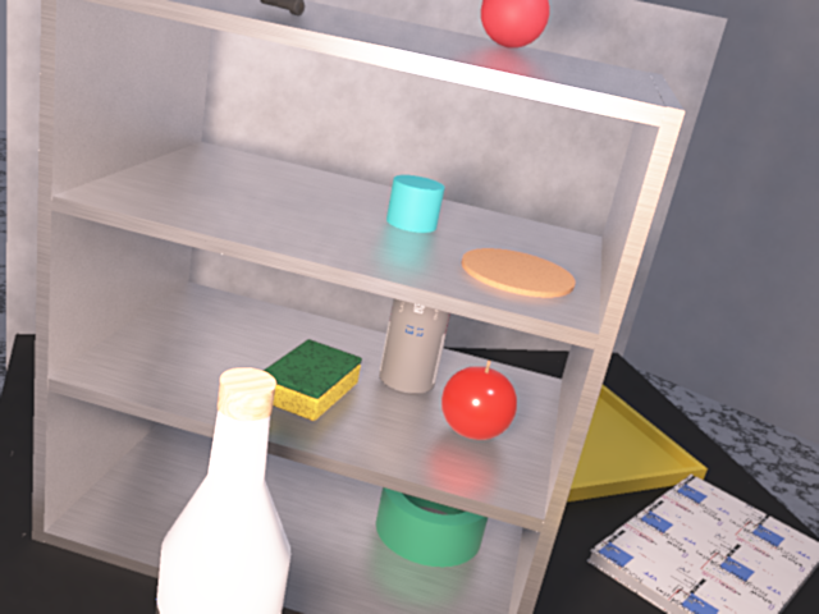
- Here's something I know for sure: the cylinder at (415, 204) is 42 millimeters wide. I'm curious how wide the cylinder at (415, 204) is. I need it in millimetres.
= 42
